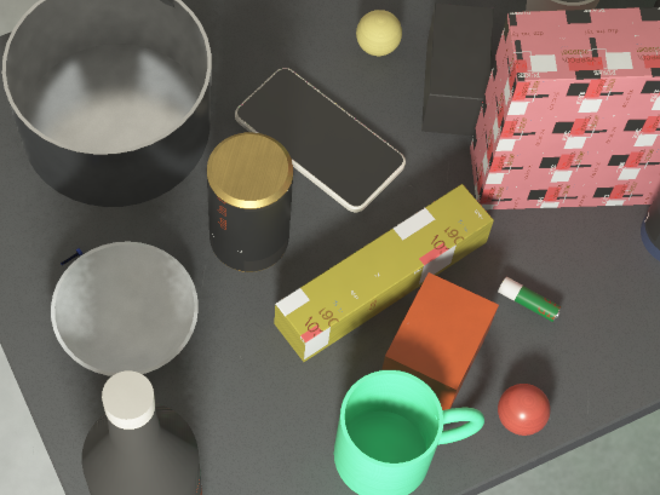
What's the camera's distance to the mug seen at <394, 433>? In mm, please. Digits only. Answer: 1158
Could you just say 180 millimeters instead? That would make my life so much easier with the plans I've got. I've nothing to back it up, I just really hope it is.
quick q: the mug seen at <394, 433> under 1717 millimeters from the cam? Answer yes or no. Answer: yes
